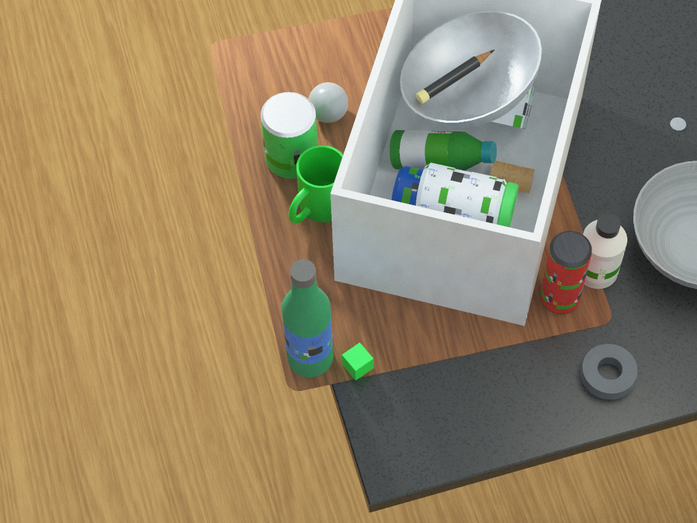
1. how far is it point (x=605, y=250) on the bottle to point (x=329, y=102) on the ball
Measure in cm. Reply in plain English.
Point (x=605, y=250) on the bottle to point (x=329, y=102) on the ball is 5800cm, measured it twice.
Roughly 45cm. The 5800cm figure must have the wrong number or unit.
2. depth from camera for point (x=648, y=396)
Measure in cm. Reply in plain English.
Roughly 199cm from the viewpoint.
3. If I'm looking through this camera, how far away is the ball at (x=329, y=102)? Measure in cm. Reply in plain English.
It's roughly 215cm from the lens.
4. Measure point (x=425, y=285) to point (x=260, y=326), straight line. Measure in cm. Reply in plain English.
Approximately 99cm.
